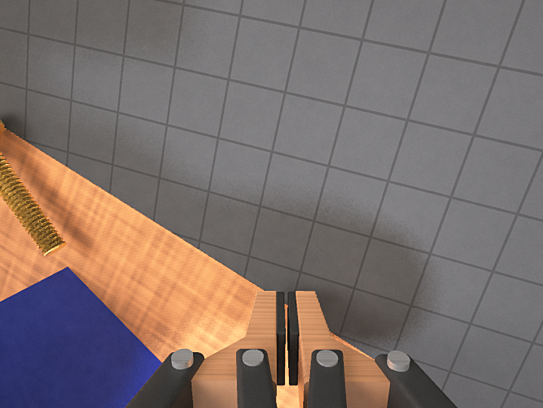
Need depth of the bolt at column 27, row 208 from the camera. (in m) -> 0.121 m
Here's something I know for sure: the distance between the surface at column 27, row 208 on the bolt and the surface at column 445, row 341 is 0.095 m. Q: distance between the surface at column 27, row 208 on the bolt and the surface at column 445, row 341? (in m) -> 0.095 m
